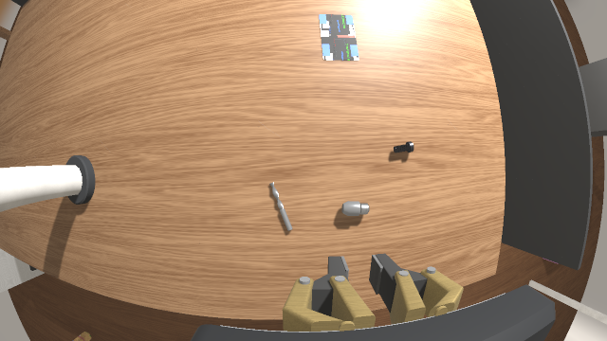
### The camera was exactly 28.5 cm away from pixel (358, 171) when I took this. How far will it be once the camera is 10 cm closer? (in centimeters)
18.5 cm

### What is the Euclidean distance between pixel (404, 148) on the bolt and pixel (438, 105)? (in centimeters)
9.4 cm

